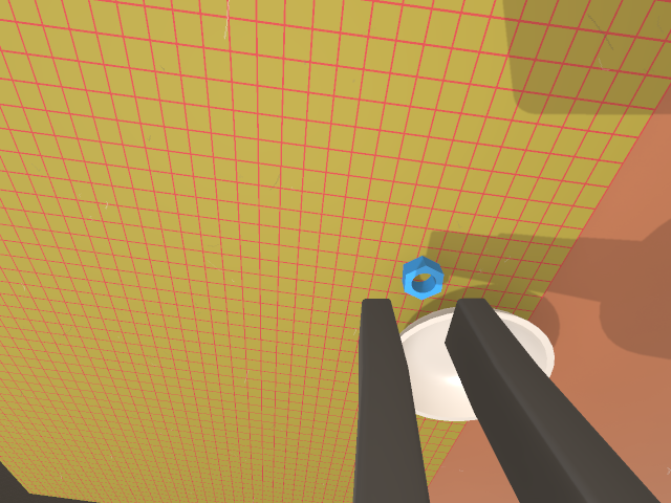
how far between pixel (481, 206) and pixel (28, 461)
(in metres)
about 0.412 meters
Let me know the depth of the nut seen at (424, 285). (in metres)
about 0.136 meters
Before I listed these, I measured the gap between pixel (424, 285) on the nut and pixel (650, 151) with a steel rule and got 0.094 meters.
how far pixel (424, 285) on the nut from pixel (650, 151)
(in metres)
0.094 meters
